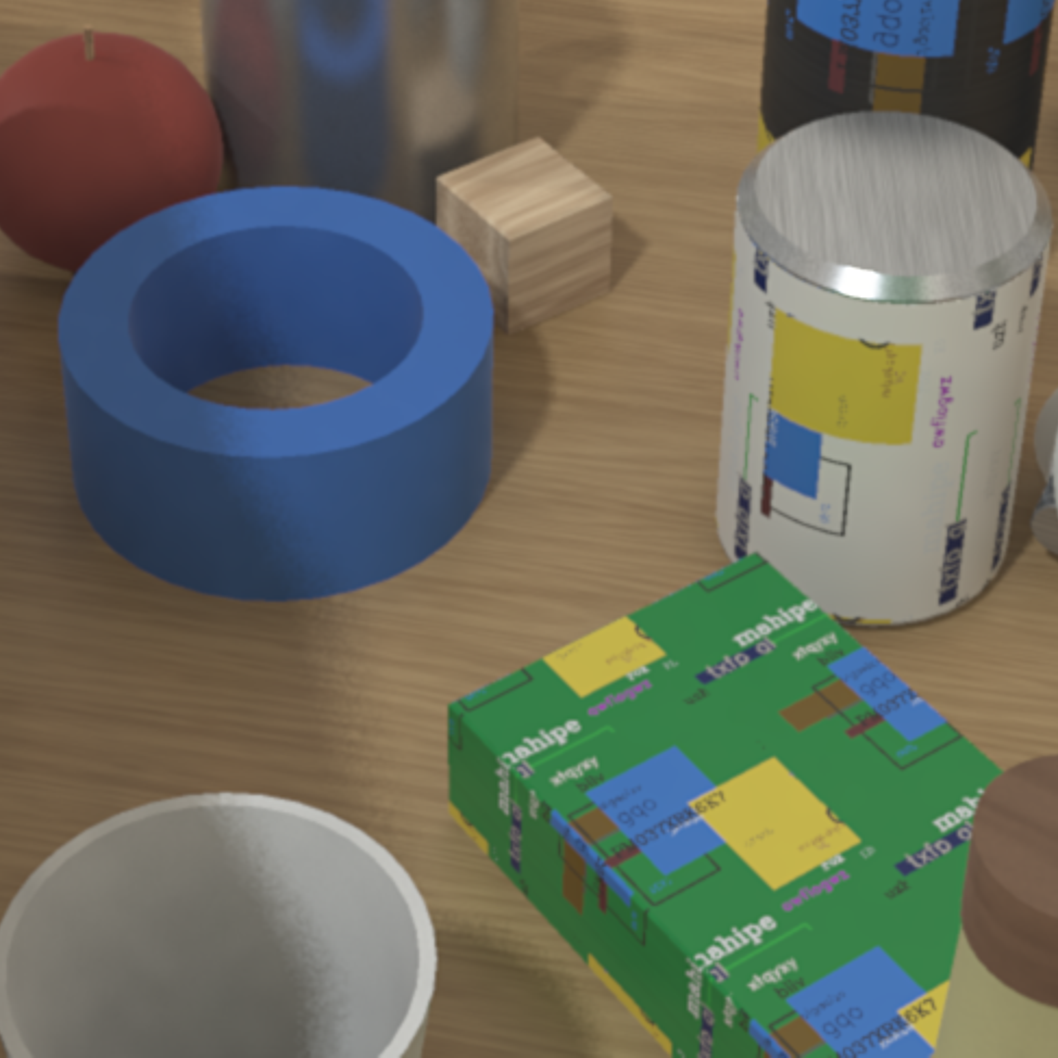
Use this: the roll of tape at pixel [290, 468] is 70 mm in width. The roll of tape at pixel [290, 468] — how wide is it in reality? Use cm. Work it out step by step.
Actual size = 7.0 cm, as given
Answer: 7.0 cm
